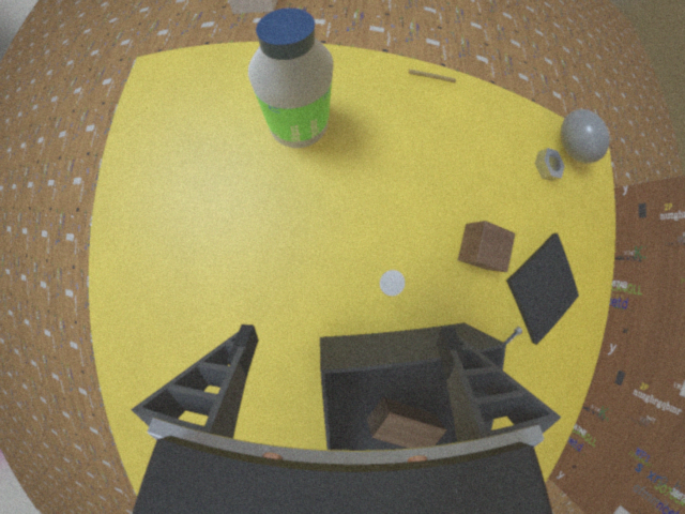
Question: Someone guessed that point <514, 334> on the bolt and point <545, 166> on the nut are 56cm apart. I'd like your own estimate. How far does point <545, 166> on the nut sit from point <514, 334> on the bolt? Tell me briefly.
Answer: Straight line: 18.2cm.

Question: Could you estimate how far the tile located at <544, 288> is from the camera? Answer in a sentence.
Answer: Its depth is about 23.6cm.

